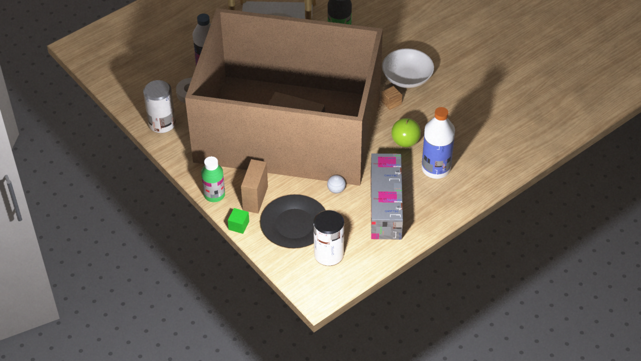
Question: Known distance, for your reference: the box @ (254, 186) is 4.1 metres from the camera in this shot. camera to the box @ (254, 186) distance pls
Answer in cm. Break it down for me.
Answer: Distance = 410.0 cm, as given
So the depth is 410.0 cm.
